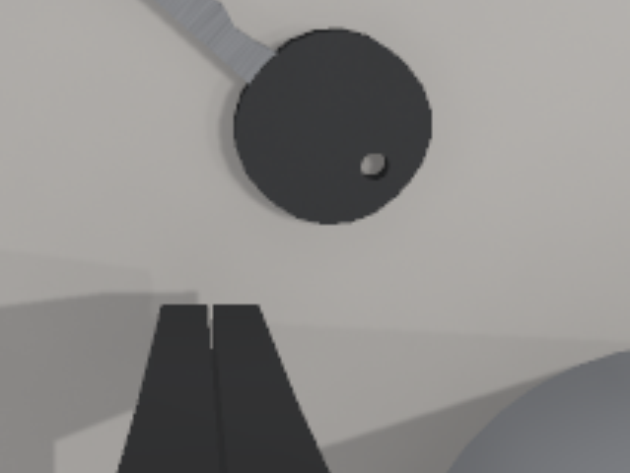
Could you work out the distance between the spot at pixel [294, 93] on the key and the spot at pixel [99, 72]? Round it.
0.03 m.
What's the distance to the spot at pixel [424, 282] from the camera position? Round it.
0.18 m.
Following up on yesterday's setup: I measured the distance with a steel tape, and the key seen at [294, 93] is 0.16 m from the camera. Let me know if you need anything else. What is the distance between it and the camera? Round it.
0.16 m.
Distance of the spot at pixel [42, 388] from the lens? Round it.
0.17 m.
